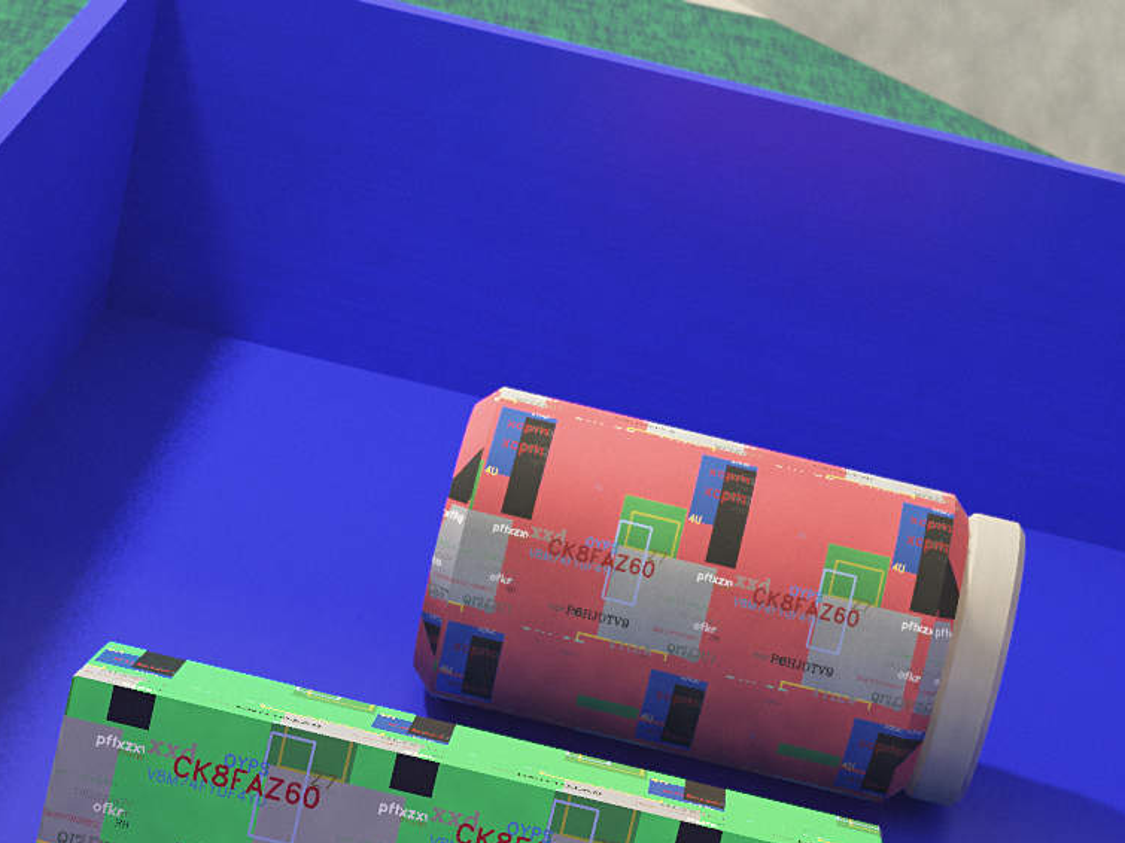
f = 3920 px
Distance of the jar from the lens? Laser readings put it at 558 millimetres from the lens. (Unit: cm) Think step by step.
Depth = 55.8 cm (as stated)
No estimate is needed, so the answer is 55.8 cm.
